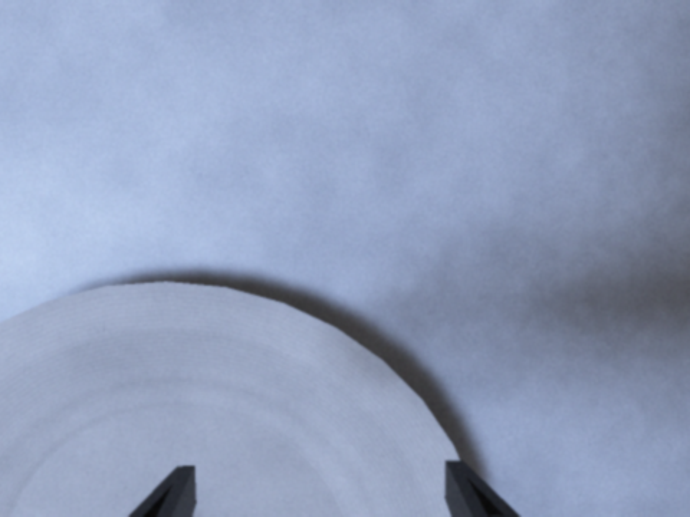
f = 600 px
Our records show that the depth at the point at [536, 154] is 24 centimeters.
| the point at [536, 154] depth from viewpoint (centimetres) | 24 |
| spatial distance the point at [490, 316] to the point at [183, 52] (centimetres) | 16 |
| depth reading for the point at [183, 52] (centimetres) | 22.8 |
